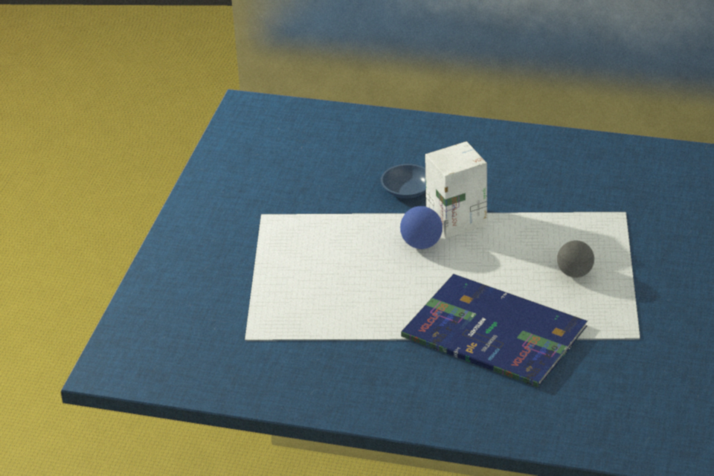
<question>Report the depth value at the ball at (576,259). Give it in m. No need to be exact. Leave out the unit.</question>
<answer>2.9</answer>
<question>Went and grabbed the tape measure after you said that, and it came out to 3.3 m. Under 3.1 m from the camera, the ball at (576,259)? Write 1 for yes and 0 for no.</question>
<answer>0</answer>
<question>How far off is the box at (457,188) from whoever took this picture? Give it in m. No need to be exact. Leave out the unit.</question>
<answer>3.4</answer>
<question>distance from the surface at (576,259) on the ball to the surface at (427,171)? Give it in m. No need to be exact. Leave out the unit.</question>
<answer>0.3</answer>
